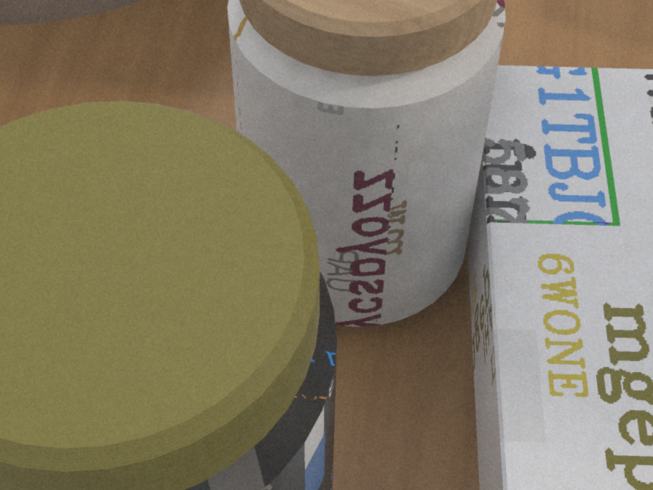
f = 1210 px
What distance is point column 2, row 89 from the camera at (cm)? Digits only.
37.8
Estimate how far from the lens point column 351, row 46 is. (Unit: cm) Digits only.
24.1
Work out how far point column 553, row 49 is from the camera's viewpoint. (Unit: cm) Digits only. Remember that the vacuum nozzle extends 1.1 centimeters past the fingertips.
39
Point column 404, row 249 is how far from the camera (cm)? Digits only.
29.5
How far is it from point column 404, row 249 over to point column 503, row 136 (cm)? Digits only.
4.5
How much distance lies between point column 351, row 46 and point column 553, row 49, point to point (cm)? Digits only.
16.6
